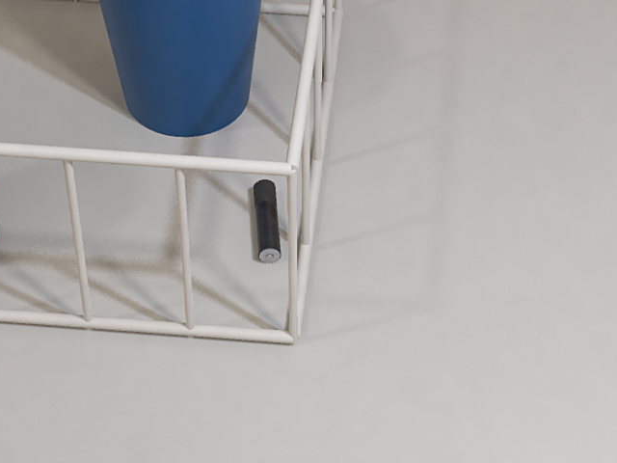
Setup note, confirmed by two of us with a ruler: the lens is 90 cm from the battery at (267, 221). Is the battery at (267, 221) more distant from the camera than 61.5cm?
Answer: Yes.
